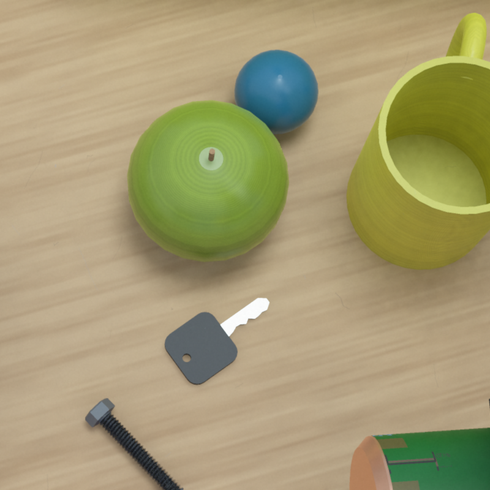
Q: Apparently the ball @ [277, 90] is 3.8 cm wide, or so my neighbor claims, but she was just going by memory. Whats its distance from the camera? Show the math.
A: Real size ≈ 3.8 cm
Edge pixels: (246, 63), (310, 114)
Size in pixels = sqrt((310 - 246)^2 + (114 - 63)^2) = 82 px
Focal length ≈ 1450 px
Depth = focal length * real size / size in pixels = 1450 * 3.8 / 82 = 67.2 cm
